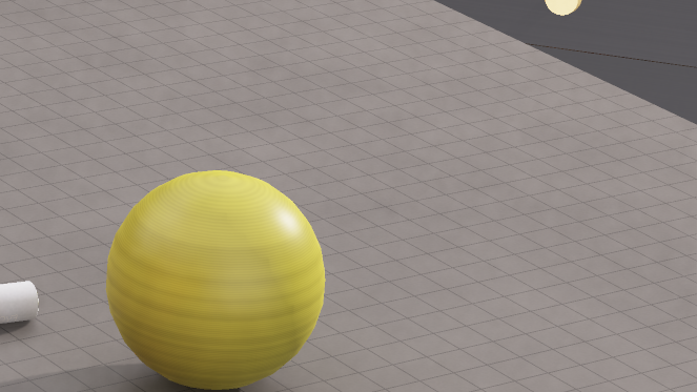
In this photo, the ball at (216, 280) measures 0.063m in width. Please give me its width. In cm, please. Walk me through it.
Real span = 6.3 cm, as given
Answer: 6.3 cm
